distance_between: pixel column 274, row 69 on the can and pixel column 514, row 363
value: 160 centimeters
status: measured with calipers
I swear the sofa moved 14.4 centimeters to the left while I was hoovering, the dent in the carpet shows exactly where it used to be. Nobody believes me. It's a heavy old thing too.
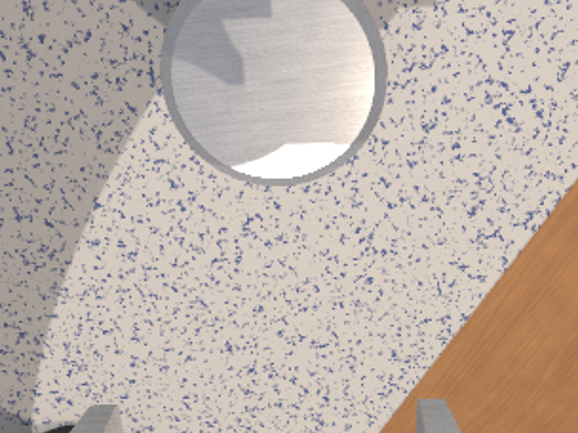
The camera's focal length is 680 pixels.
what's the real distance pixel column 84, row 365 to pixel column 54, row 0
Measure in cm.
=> 23.7
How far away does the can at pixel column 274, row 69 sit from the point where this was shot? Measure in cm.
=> 24.5
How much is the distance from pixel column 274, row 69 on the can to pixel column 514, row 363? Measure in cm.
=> 160
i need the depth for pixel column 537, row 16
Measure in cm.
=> 37.9
